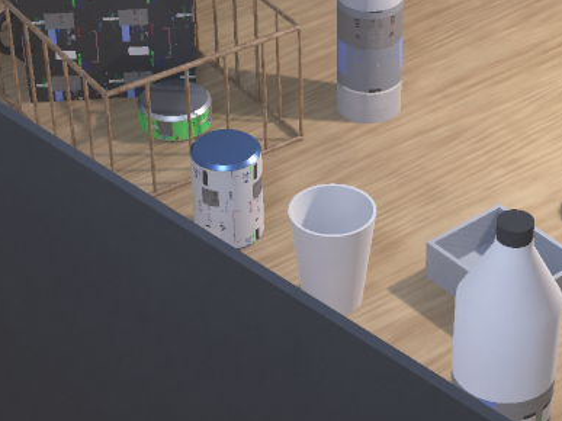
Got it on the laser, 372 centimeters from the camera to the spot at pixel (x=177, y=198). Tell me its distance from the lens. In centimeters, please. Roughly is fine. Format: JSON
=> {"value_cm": 372}
